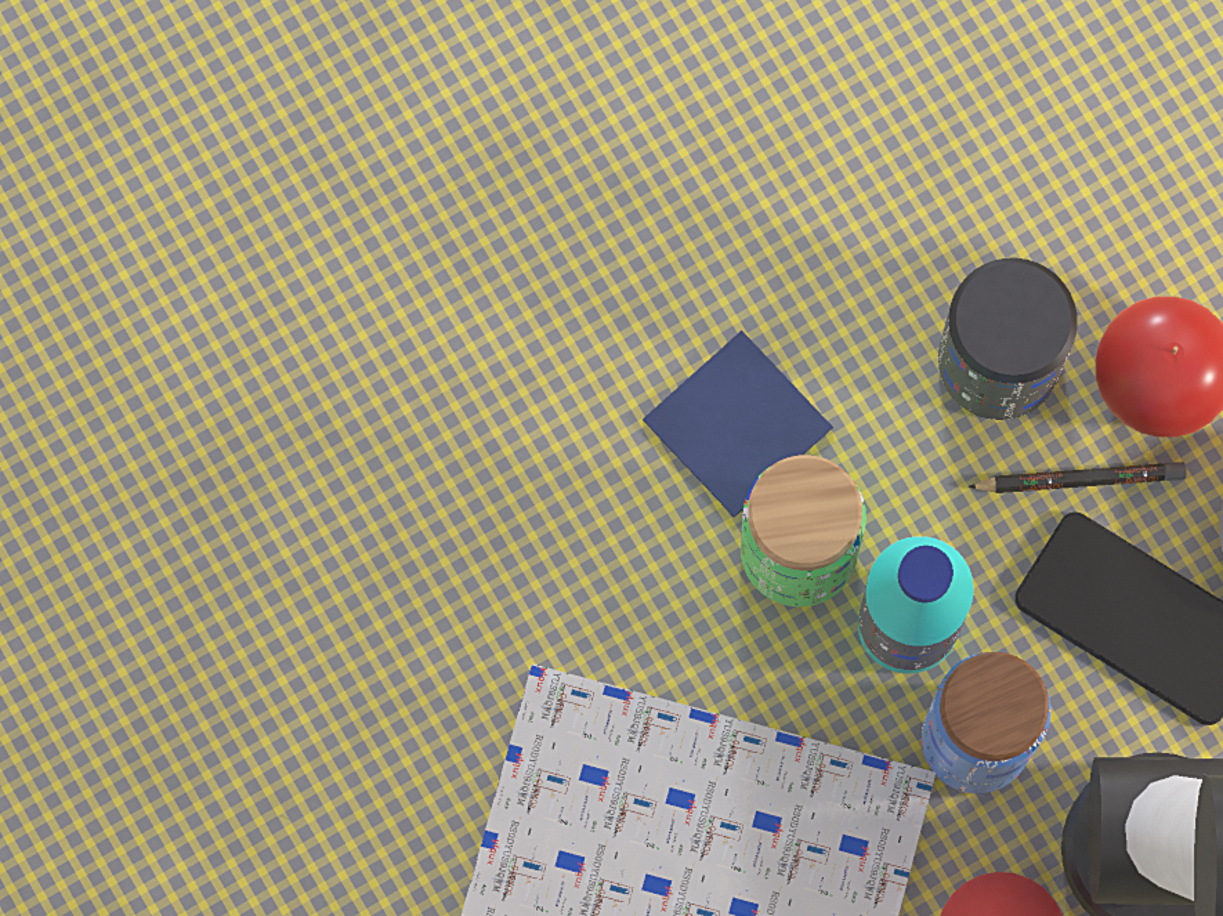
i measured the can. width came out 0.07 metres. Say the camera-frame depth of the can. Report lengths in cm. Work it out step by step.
True span ≈ 7.0 cm (your figure)
Opposite edges: (947, 318), (1066, 358)
Span in the image = √((1066 - 947)² + (358 - 318)²) = 126 px
Focal length ≈ 4120 px
Depth = focal length · true span / span in the image = 4120 · 7.0 / 126 = 228.9 cm
